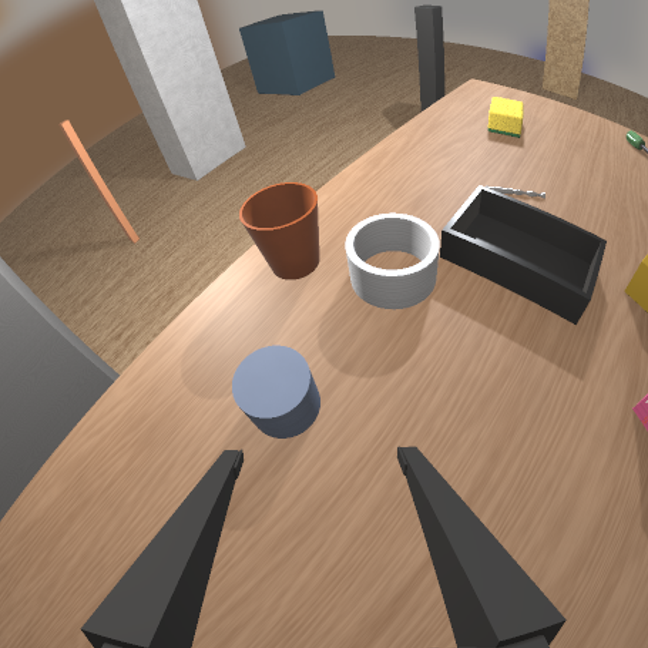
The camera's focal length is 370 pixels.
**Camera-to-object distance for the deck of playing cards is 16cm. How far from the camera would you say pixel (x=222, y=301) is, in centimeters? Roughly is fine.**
41

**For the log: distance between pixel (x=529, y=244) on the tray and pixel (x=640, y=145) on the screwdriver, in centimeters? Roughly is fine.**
47

